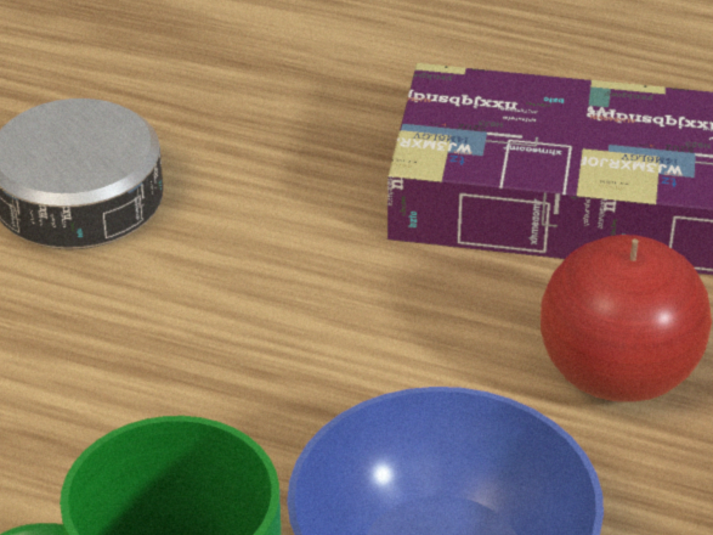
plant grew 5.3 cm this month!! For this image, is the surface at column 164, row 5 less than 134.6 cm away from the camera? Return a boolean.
true

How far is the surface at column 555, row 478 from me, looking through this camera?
approximately 78.9 cm

